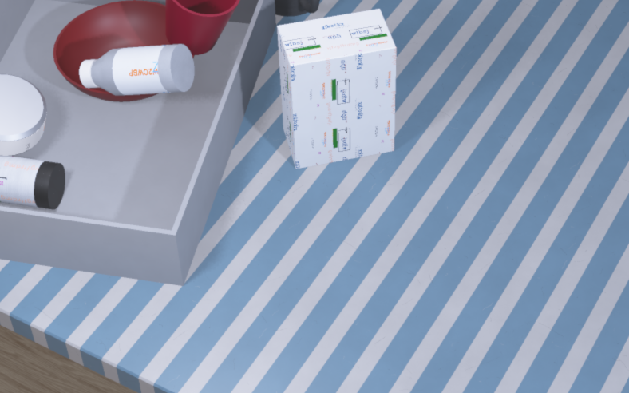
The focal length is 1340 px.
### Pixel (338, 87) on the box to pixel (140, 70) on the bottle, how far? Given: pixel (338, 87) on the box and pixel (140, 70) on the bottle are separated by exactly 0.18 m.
Going straight from pixel (338, 87) on the box to pixel (140, 70) on the bottle covers 0.18 m.

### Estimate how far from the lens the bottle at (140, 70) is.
Relative to the camera, the bottle at (140, 70) sits at a depth of 1.21 m.

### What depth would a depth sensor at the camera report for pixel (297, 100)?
Pixel (297, 100) is at a depth of 1.17 m.

